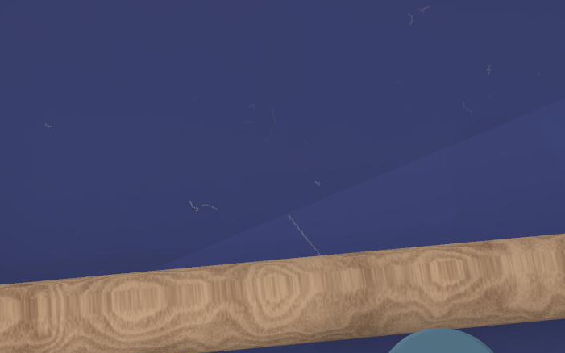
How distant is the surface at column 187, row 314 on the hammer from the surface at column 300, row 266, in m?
0.035
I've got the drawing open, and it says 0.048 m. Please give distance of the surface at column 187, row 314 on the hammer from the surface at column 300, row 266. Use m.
0.048
